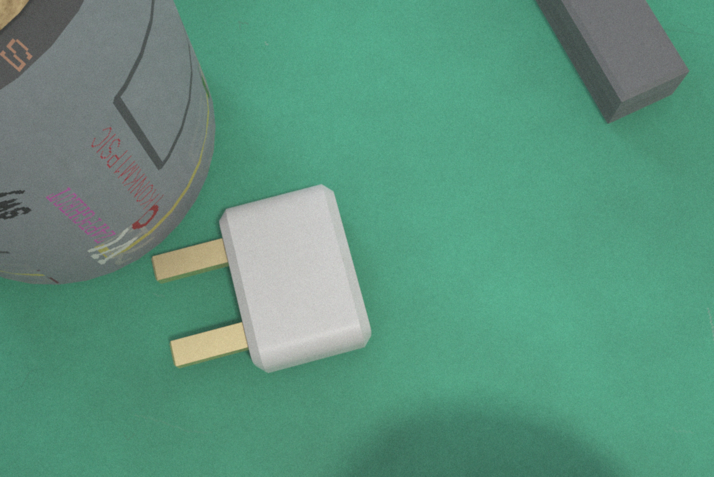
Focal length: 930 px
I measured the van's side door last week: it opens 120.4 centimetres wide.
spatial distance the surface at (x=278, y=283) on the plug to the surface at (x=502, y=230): 6.1 centimetres
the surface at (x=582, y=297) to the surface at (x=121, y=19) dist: 13.6 centimetres
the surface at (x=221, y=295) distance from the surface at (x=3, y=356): 5.7 centimetres
